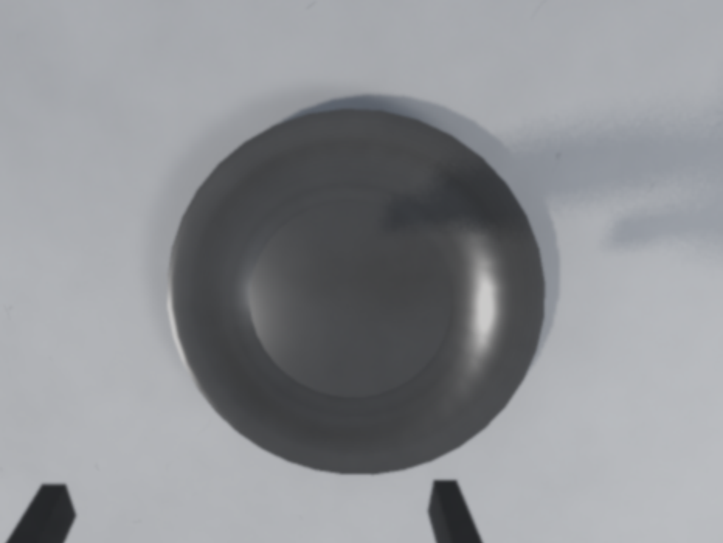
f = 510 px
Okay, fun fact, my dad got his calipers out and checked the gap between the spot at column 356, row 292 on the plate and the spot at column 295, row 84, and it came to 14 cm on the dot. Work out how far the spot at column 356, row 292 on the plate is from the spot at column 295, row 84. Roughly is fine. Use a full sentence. Going straight from the spot at column 356, row 292 on the plate to the spot at column 295, row 84 covers 14 cm.
